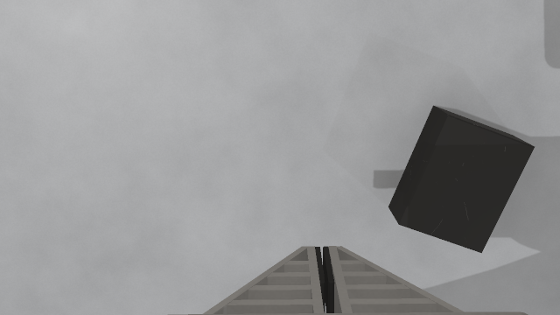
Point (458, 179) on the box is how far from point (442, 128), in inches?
1.3in
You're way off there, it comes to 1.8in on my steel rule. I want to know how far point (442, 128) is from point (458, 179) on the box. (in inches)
1.8in
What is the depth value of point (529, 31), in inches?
18.3in
